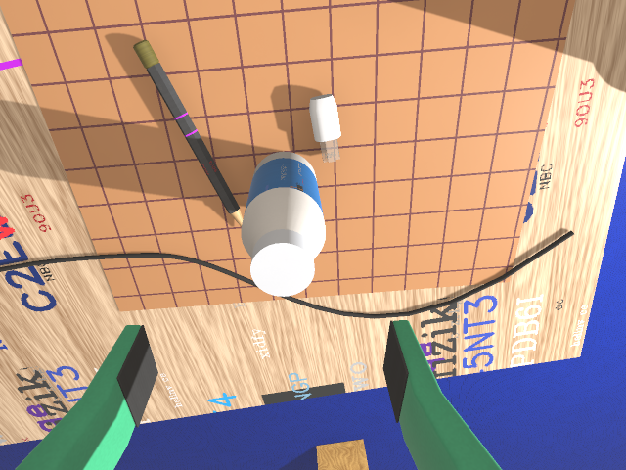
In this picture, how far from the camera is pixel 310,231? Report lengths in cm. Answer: Close to 19.1 centimetres.
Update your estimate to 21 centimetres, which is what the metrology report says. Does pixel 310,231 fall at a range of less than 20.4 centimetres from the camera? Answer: No.
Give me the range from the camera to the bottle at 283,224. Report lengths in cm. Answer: That's 20.3 centimetres.
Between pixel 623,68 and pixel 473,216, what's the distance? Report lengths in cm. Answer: 14.2 centimetres
